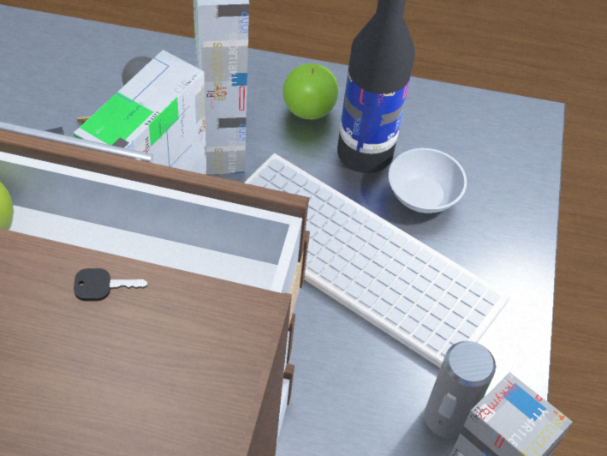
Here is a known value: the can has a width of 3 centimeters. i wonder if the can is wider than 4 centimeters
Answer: nope
